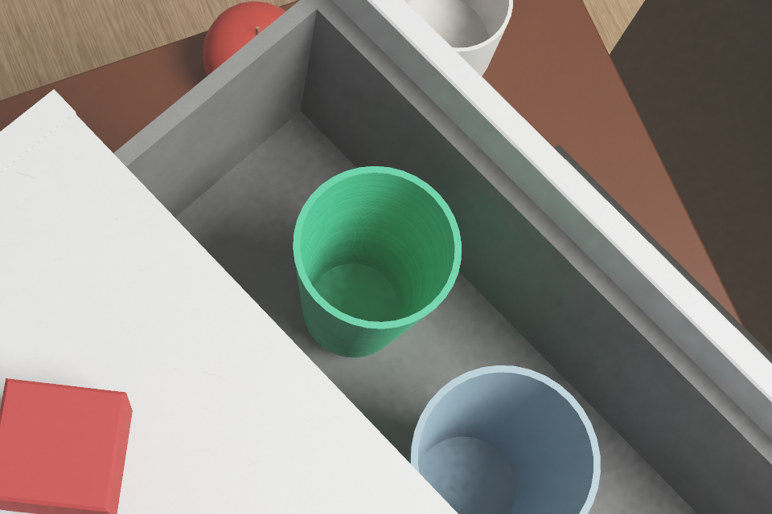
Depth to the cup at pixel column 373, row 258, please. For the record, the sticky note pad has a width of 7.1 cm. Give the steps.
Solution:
Physical size ~ 8.1 cm
Edge pixels: (301, 305), (442, 197)
Size in pixels = sqrt((442 - 301)**2 + (305 - 197)**2) = 178 px
Focal length ~ 1390 px
Distance from the camera = focal length * physical size / size in pixels = 1390 * 8.1 / 178 = 63.3 cm
